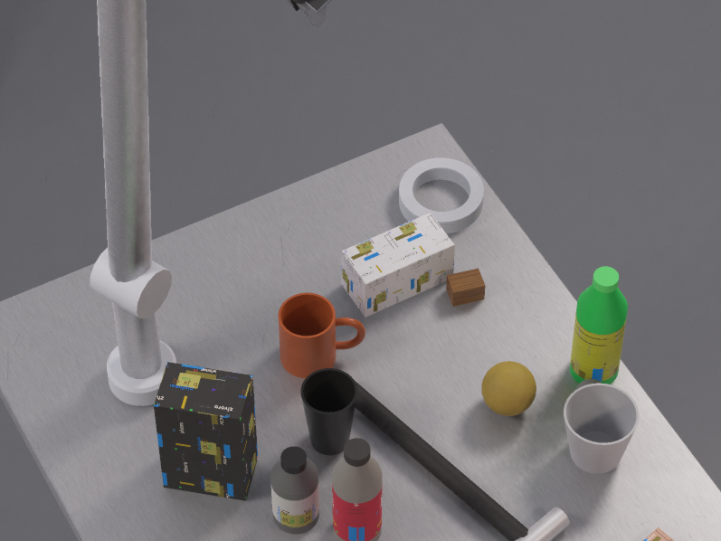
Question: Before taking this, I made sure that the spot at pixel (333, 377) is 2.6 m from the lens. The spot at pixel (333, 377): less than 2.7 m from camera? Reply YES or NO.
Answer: YES

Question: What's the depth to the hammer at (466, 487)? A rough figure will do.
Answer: 2.6 m

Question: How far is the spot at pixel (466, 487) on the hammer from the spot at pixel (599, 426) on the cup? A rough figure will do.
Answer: 0.2 m

